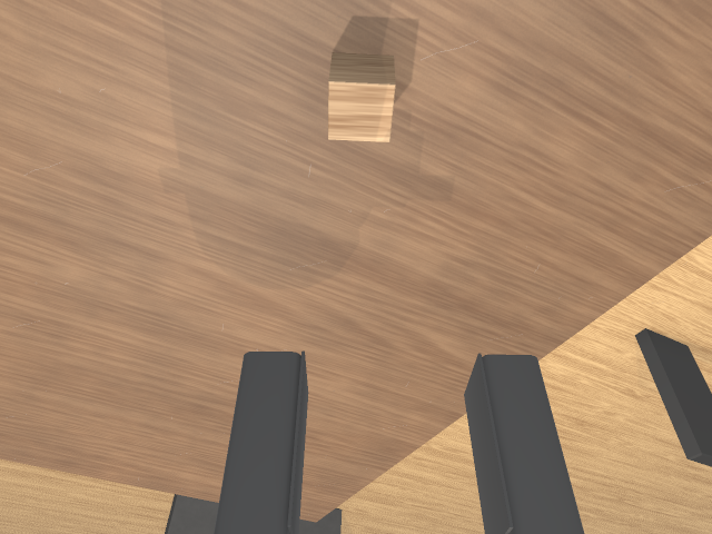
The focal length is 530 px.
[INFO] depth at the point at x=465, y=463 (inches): 87.8
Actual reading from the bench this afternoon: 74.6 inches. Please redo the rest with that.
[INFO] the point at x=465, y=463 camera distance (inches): 74.6
